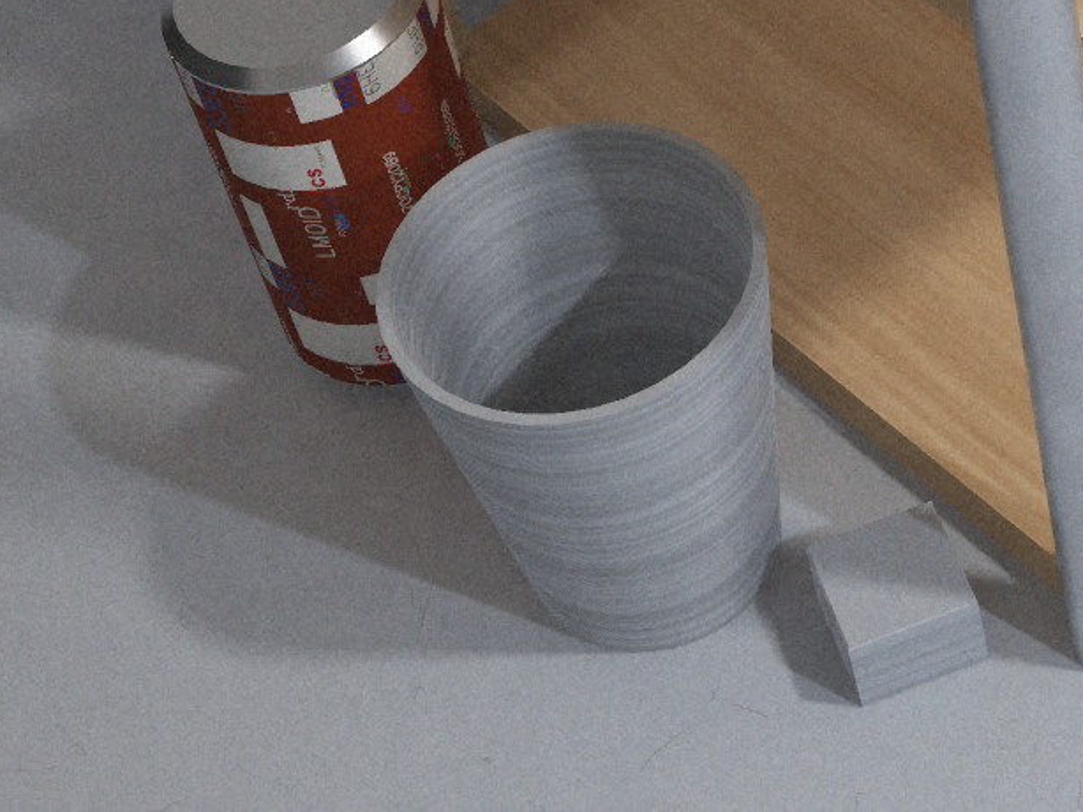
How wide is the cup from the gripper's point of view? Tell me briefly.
3.3in

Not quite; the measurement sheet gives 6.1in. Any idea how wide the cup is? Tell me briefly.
You said it's 6.1in.

